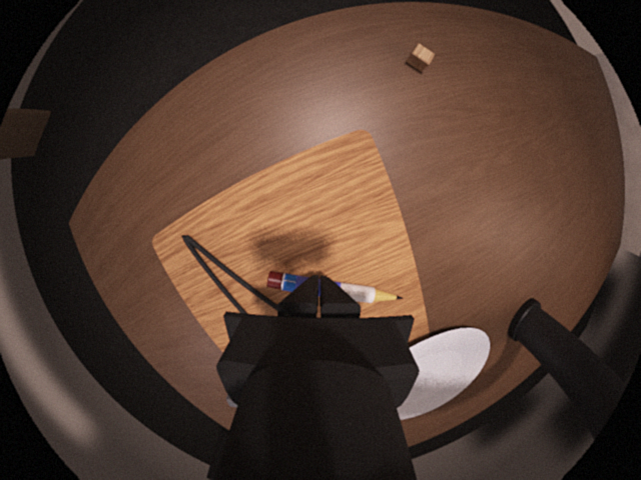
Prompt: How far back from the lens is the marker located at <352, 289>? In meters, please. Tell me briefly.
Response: In camera coordinates, the marker located at <352, 289> has a depth of 0.205 meters.

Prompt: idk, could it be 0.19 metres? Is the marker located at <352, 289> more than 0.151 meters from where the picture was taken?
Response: Yes

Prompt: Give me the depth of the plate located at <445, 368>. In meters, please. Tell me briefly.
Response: The z-distance from the camera to the plate located at <445, 368> is 0.267 meters.

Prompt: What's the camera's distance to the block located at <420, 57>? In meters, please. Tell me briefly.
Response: The z-distance from the camera to the block located at <420, 57> is 0.136 meters.

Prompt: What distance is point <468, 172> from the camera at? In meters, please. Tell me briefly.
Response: The camera is separated from point <468, 172> by 0.188 meters.

